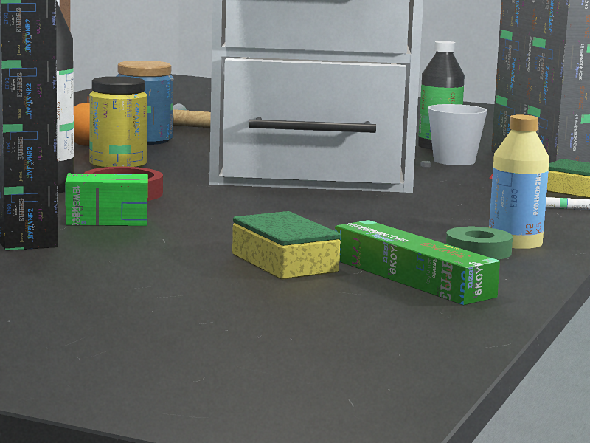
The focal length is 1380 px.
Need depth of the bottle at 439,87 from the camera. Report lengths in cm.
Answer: About 202.7cm.
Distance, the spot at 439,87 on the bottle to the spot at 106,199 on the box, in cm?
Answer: About 67.6cm.
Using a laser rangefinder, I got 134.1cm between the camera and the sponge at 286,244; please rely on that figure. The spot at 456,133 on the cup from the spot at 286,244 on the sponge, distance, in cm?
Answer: About 64.3cm.
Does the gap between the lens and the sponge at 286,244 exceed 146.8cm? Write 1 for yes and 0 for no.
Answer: 0
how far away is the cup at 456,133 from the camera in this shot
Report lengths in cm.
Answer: About 192.2cm.
